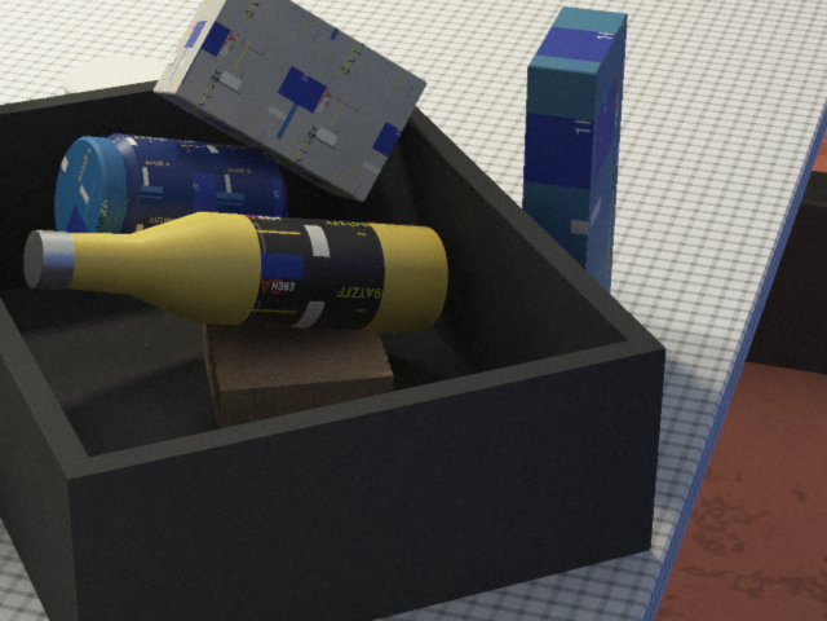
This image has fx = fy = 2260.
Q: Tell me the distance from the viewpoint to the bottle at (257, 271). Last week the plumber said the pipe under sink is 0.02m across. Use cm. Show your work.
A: Actual span ≈ 23.5 cm
Edge pixels: (25, 257), (447, 282)
Apparent span = sqrt((447 - 25)^2 + (282 - 257)^2) = 423 px
Distance = focal length * actual span / apparent span = 2260 * 23.5 / 423 = 125.6 cm
